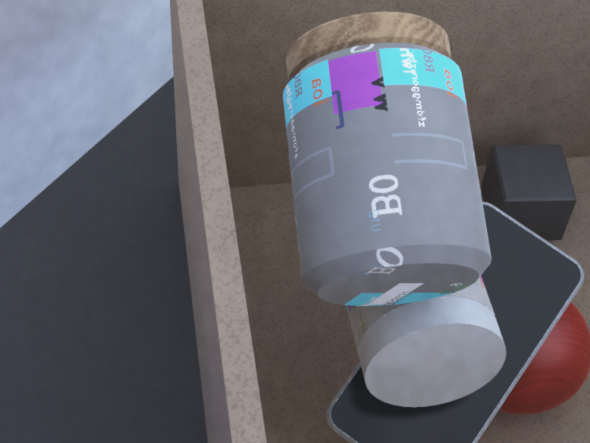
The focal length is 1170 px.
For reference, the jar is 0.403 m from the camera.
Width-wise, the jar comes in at 0.066 m.
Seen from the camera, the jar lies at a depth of 0.403 m.
